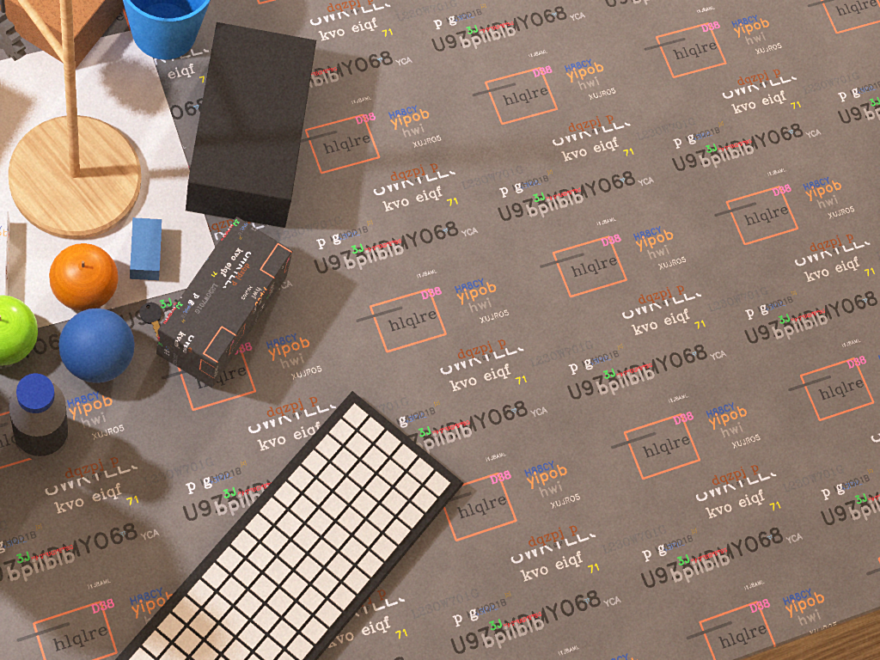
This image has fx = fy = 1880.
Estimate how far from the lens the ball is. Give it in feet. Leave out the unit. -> 5.3
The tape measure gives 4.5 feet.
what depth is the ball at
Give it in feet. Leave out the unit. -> 4.5
